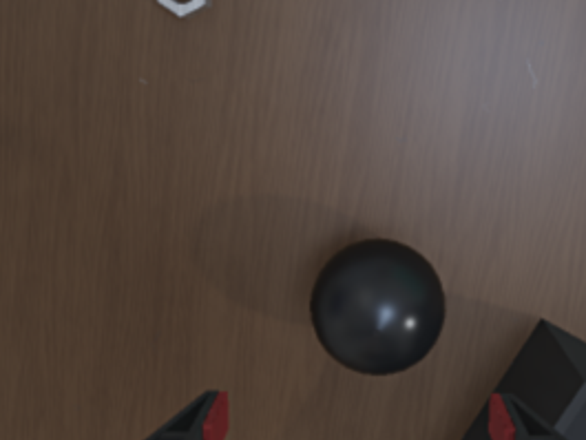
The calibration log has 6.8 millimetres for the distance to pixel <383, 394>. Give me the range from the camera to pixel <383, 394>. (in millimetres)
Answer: About 293 millimetres, going by the photo. Is 6.8 millimetres a typo?
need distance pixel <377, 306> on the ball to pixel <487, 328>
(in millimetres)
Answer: About 81 millimetres
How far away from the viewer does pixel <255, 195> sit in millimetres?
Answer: About 280 millimetres
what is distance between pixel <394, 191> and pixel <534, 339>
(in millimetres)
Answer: About 93 millimetres
